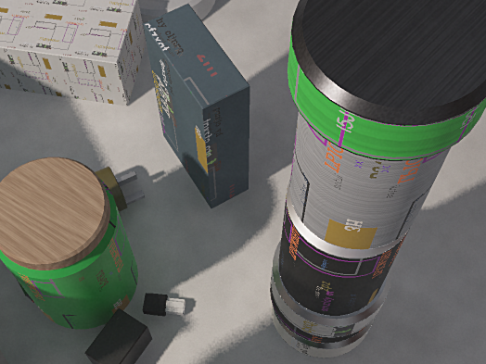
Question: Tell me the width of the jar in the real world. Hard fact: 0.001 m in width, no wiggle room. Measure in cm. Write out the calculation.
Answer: 0.001 m can't be right, so I'll go by the picture.
Depth ≈ 50.7 cm
Edges: (17, 279), (115, 203)
Size in pixels = √((115 − 17)² + (279 − 203)²) = 124 px
Focal length ≈ 720 px
Actual size = depth × size in pixels ÷ focal length = 50.7 × 124 ÷ 720 = 8.7 cm
